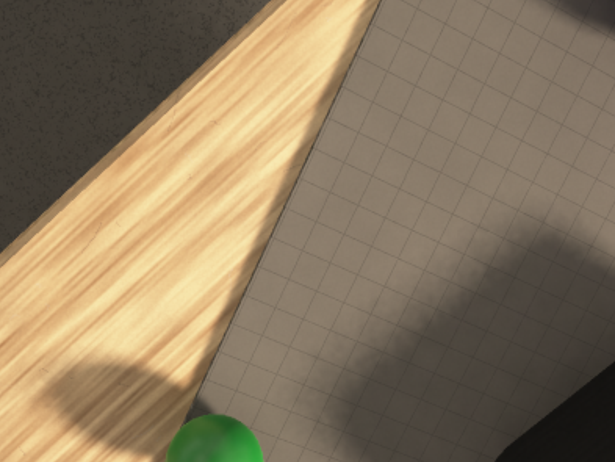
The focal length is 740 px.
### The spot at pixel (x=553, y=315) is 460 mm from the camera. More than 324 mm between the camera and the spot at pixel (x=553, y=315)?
Yep

